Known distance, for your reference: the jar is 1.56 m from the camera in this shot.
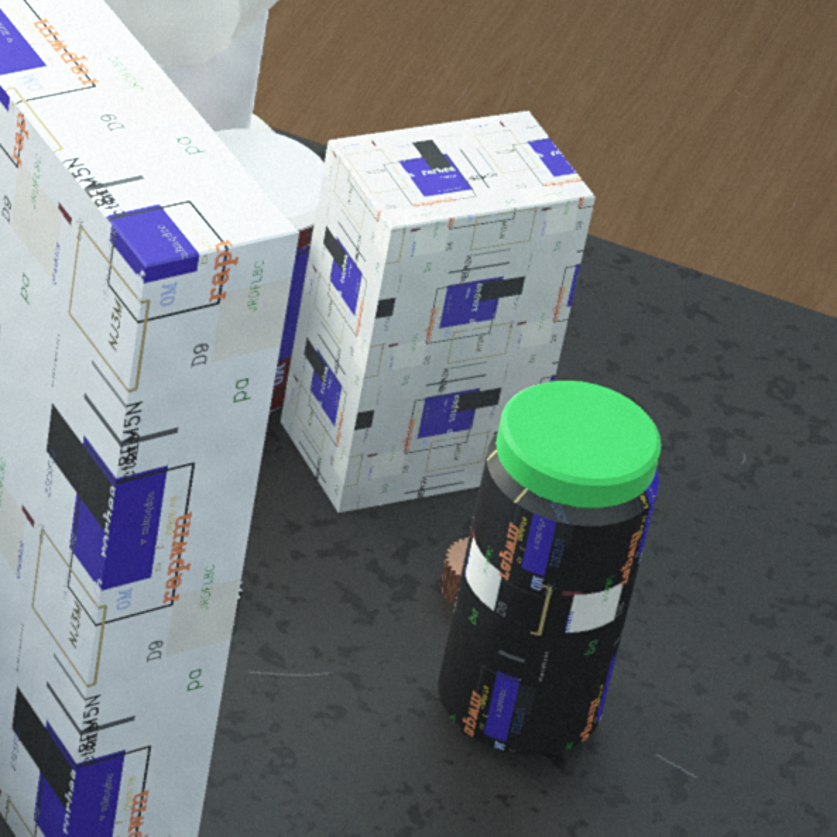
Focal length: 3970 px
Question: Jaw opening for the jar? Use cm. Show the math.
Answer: Depth ≈ 156.0 cm (your figure)
Edges: (466, 549), (633, 586)
Size in the image = sqrt((633 - 466)^2 + (586 - 549)^2) = 171 px
Actual size = depth * size in the image / focal length = 156.0 * 171 / 3970 = 6.7 cm
